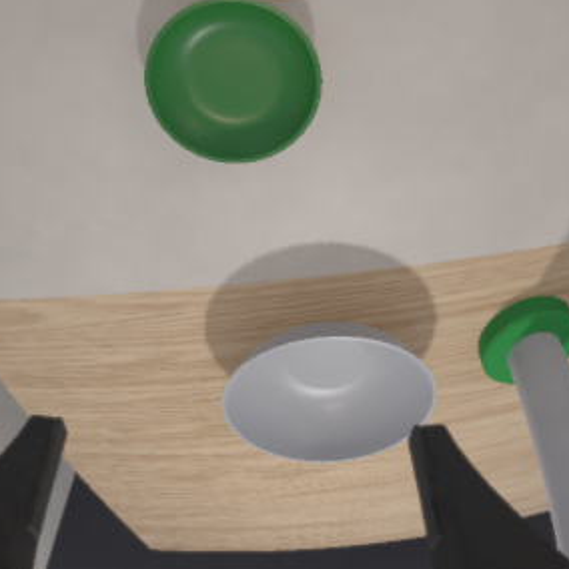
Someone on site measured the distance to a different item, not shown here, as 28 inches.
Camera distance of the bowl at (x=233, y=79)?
around 11.1 inches
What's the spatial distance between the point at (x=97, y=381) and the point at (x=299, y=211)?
around 10.5 inches
